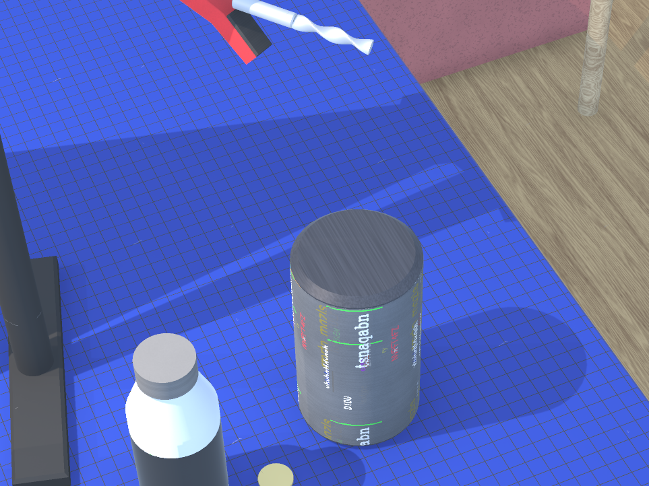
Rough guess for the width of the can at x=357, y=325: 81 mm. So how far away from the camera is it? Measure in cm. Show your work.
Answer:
Real size ≈ 6.4 cm
Edges: (294, 327), (421, 327)
Size in the image = 421 − 294 = 127 px
Focal length ≈ 1650 px
Depth = focal length × real size ÷ size in the image = 1650 × 6.4 ÷ 127 = 83.1 cm
